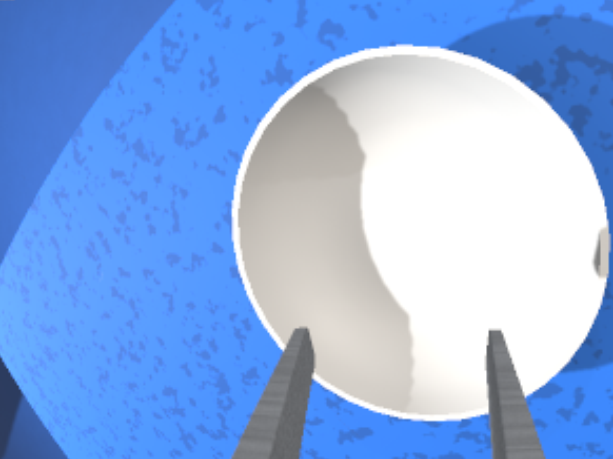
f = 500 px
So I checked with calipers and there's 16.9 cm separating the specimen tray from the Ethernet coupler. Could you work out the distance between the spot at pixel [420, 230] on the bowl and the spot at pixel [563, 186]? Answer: 6.1 cm
